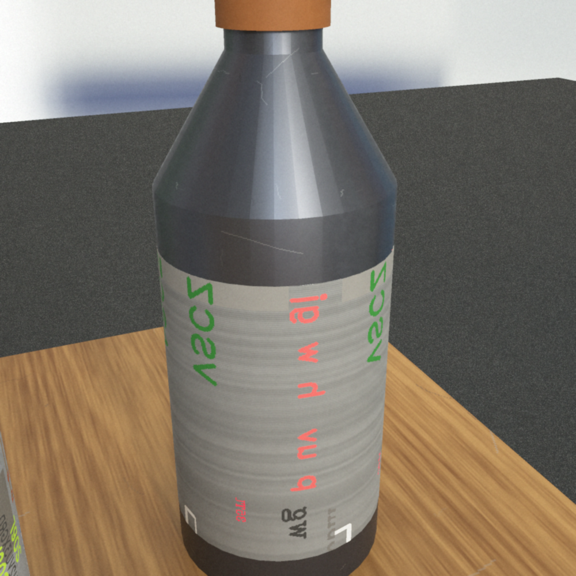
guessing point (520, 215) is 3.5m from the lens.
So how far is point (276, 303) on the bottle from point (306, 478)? approximately 0.057m
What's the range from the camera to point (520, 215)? approximately 2.639m
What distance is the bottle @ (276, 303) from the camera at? approximately 0.183m
